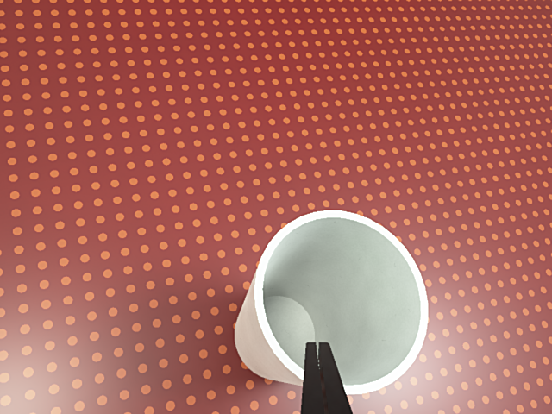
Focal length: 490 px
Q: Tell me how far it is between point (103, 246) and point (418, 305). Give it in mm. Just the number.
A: 181
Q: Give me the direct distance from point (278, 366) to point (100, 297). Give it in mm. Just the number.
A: 130
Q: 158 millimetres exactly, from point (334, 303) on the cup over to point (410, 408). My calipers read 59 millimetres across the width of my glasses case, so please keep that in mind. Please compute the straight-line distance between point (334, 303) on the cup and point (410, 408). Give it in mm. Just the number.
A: 158
